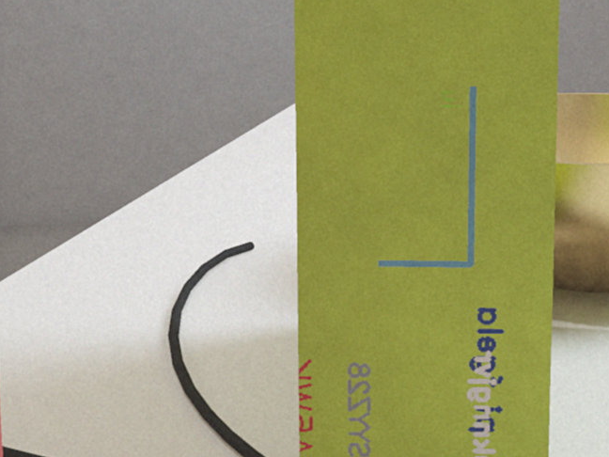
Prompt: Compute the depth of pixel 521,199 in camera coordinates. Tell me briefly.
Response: Somewhere near 40.7cm.

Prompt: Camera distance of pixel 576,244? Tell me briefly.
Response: About 60.5cm.

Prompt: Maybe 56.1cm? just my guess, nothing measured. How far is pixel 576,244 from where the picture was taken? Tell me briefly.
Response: Close to 60.5cm.

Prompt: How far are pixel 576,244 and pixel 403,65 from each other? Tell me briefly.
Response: roughly 22.2cm

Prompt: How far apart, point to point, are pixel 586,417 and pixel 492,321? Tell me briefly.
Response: 10.4cm or so.

